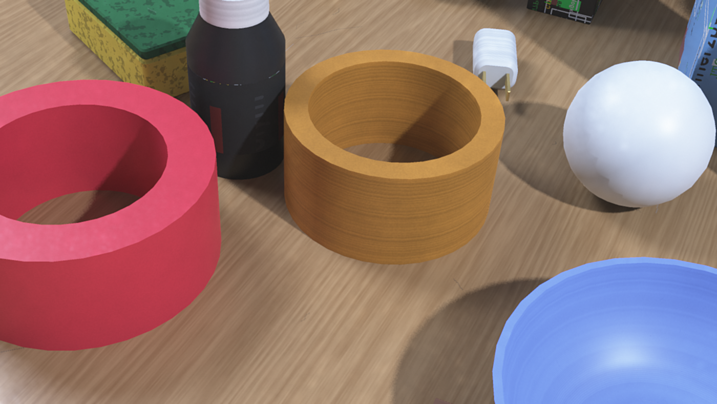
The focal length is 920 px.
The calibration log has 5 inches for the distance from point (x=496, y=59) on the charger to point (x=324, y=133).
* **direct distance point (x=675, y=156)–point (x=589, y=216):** 2 inches
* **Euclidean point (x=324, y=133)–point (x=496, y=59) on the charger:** 5 inches
